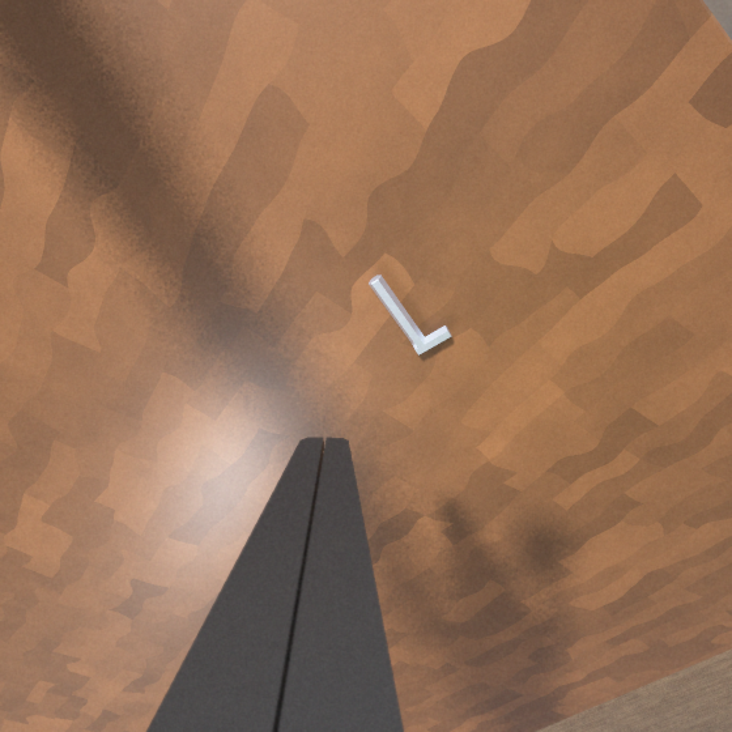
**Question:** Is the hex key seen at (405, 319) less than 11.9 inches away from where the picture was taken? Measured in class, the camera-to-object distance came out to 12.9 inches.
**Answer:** nope

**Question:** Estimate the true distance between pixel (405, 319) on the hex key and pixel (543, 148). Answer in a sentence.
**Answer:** A straight line from pixel (405, 319) on the hex key to pixel (543, 148) would be 5.7 inches long.

